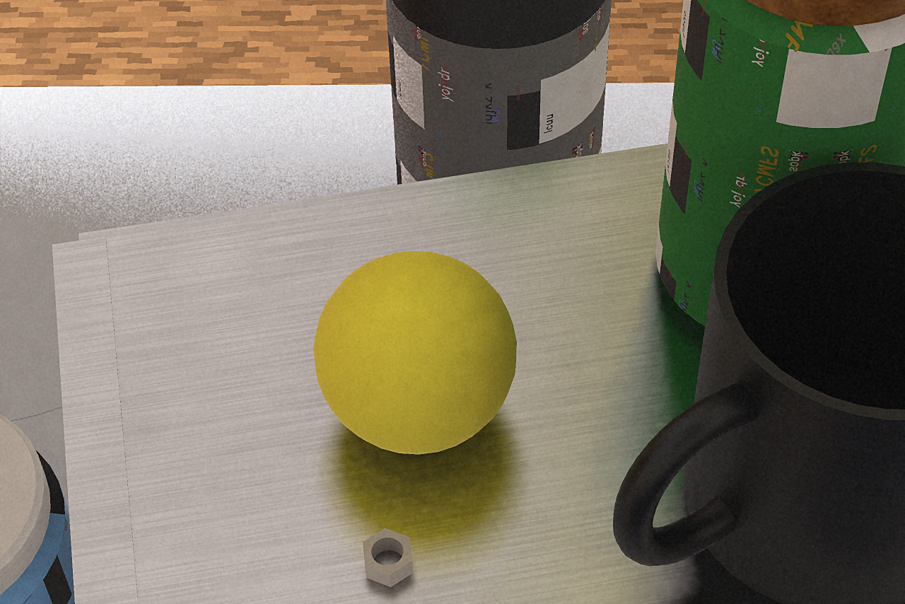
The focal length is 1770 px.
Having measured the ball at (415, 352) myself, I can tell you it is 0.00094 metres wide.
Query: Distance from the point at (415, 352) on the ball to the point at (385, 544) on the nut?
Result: Looks like 0.057 metres.
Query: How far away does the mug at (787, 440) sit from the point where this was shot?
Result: Close to 0.421 metres.
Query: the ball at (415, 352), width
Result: That 0.00094 metres doesn't fit this picture. I'd estimate 0.055 metres.
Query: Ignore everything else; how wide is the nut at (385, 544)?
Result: My estimate is 0.013 metres.
